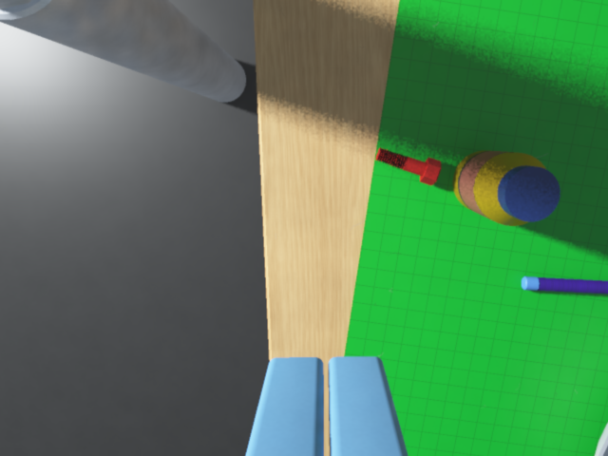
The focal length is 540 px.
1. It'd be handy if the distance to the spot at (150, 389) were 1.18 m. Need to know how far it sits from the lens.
1.22 m
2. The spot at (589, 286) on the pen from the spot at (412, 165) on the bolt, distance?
0.15 m
